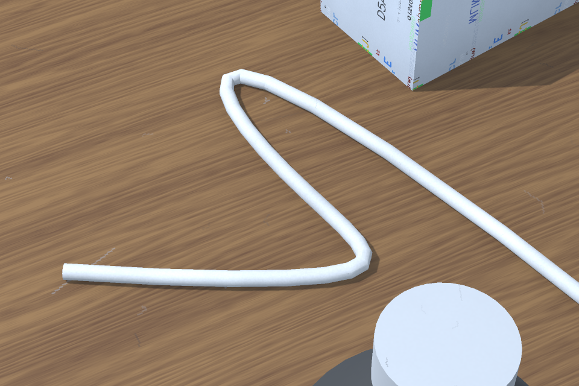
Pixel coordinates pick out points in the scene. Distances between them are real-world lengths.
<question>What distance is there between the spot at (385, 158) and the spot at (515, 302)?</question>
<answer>around 8.6 centimetres</answer>
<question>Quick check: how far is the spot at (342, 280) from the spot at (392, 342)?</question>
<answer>around 21.6 centimetres</answer>
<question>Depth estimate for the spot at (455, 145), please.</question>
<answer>around 50.5 centimetres</answer>
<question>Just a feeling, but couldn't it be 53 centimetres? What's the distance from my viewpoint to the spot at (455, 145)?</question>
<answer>around 50.5 centimetres</answer>
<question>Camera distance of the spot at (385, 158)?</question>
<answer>around 49.7 centimetres</answer>
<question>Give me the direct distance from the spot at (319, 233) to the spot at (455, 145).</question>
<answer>around 7.7 centimetres</answer>
